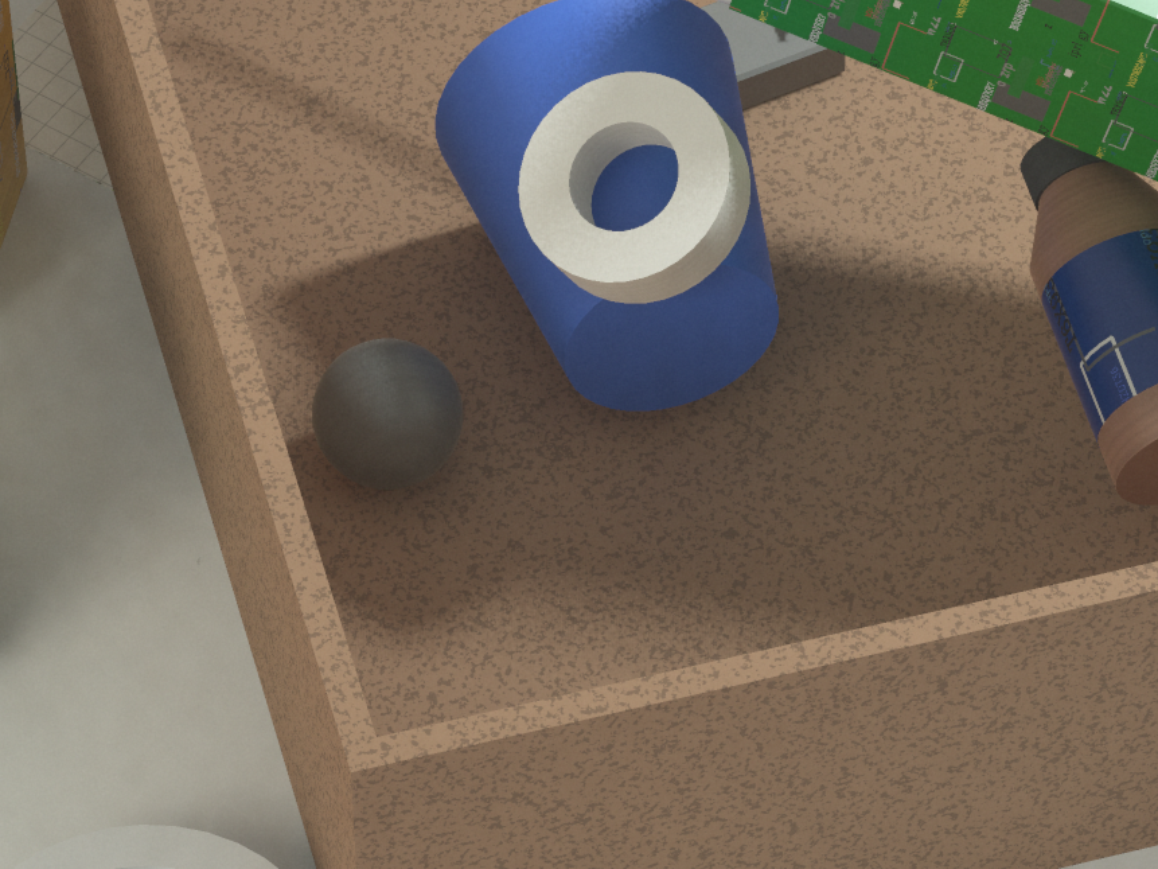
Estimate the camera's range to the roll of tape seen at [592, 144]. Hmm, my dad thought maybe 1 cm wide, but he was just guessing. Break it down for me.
Physical span ≈ 6.5 cm
Opposite edges: (554, 107), (715, 268)
Apparent span = √((715 − 554)² + (268 − 107)²) = 228 px
Focal length ≈ 6390 px
Depth = focal length × physical span ÷ apparent span = 6390 × 6.5 ÷ 228 = 182.2 cm
